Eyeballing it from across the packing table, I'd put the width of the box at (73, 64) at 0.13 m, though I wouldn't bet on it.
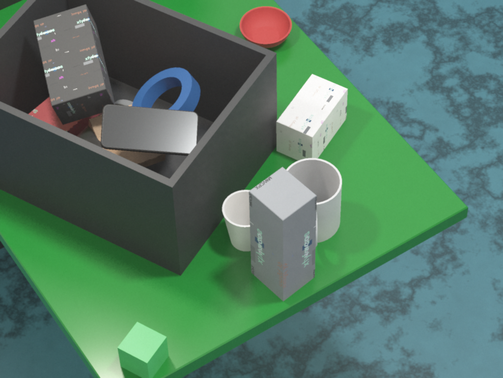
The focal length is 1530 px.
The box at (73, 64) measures 0.09 m across.
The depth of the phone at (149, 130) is 2.32 m.
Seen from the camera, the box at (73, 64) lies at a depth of 2.35 m.
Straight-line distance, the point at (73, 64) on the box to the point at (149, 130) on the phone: 0.16 m.
